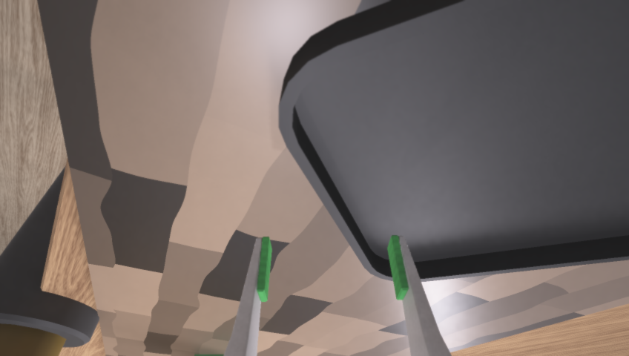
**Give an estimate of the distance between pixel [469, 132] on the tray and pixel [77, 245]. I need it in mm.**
208 millimetres.

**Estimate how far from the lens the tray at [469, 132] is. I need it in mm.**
102 millimetres.

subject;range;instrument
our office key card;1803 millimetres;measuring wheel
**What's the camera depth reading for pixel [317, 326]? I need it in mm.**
276 millimetres.

